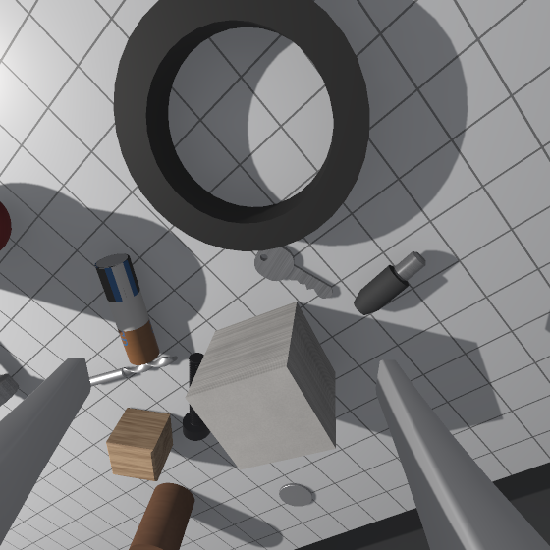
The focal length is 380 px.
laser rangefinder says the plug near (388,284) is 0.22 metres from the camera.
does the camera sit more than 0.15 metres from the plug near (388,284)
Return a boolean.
true
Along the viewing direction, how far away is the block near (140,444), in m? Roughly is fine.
0.29 metres
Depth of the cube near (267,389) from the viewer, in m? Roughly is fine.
0.2 metres
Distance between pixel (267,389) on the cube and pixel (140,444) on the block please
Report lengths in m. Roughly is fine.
0.14 metres
